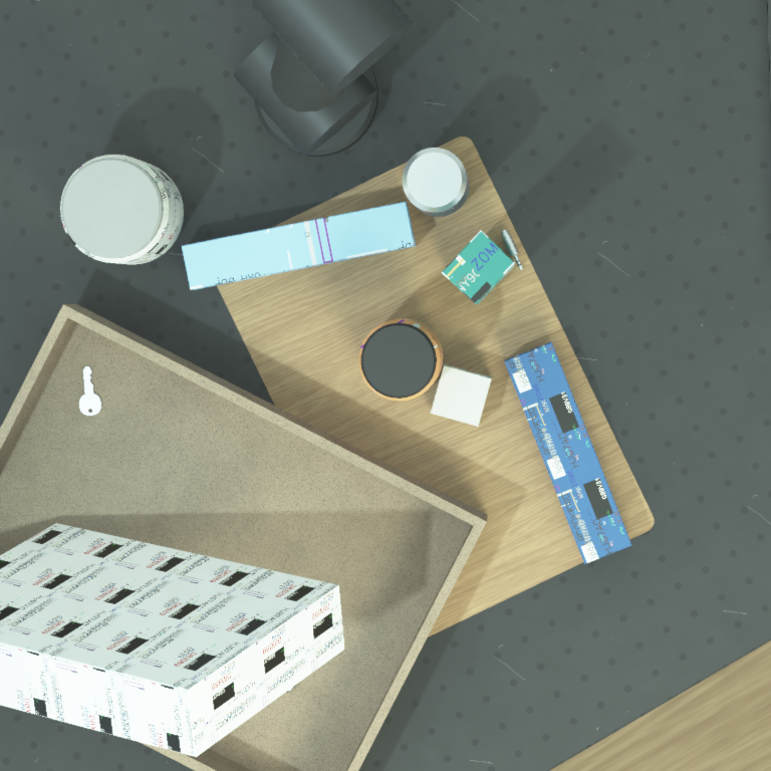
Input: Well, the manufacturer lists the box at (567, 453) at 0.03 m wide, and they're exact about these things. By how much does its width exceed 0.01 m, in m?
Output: It works out to 0.02 m.
